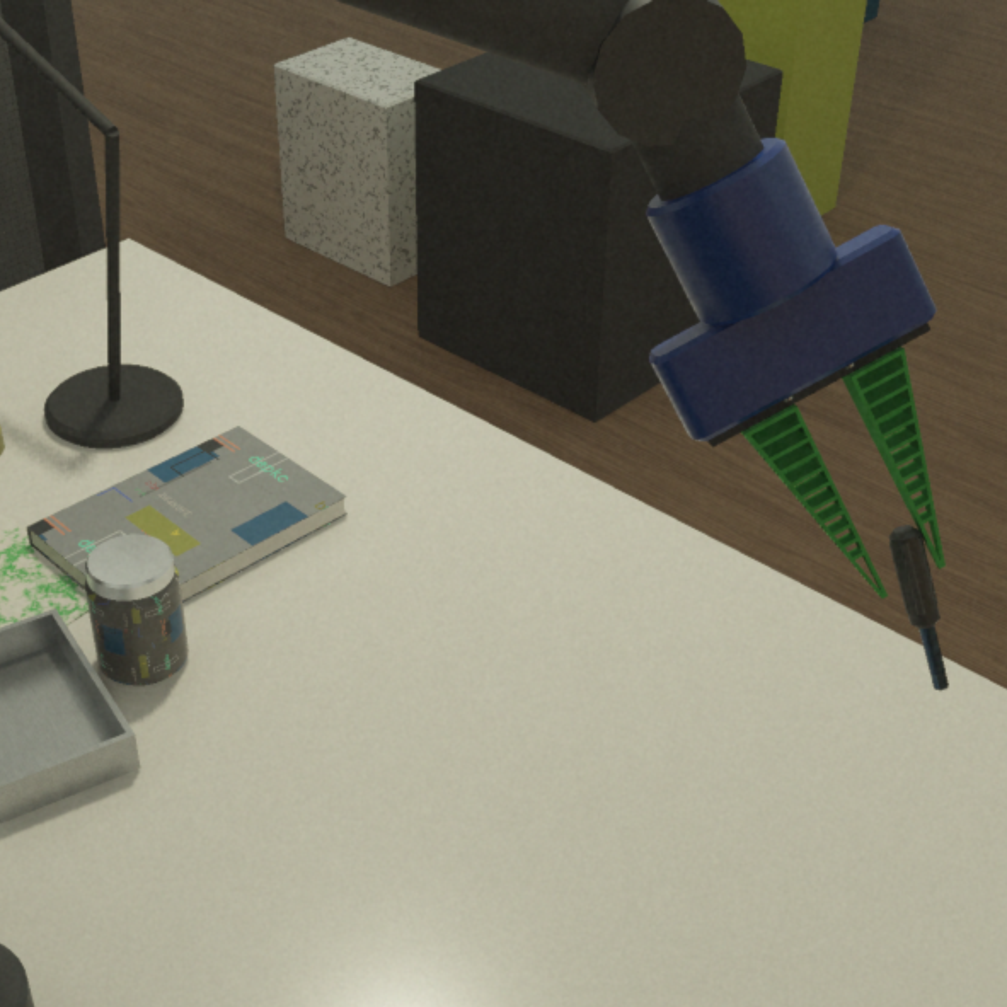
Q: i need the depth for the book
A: 1.342 m
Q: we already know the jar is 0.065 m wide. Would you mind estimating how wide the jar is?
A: 0.065 m
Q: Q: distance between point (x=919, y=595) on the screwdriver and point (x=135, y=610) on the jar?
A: 0.551 m
